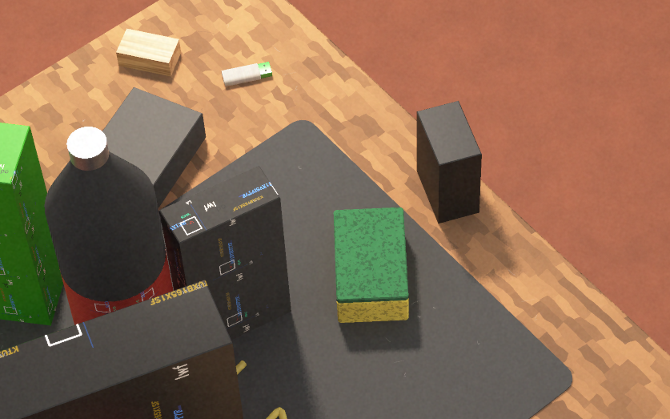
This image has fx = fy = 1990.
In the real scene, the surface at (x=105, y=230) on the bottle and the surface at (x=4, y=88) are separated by 1.29 metres, point to point.
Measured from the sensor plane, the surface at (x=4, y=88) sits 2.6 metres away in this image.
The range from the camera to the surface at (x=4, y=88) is 2.6 metres.
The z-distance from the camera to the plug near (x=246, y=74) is 1.81 metres.
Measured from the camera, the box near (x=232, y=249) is 1.55 metres away.
